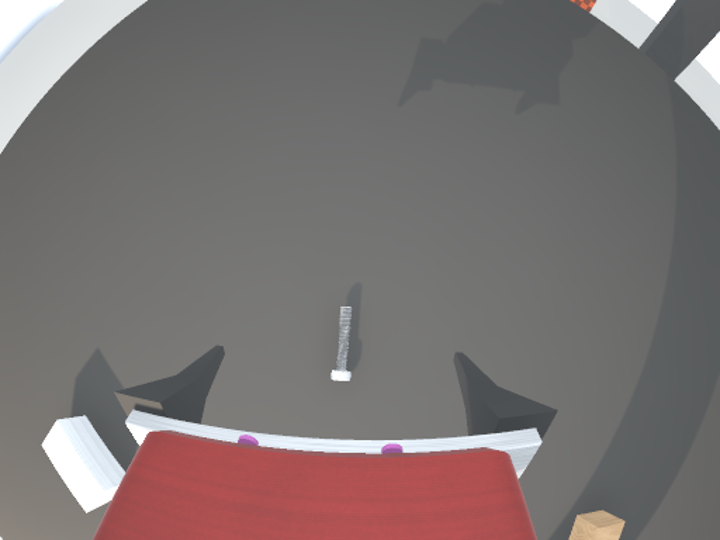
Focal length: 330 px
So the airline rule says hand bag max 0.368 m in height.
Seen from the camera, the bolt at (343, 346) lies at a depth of 0.207 m.
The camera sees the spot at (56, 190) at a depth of 0.24 m.
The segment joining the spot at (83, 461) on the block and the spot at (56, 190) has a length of 0.271 m.
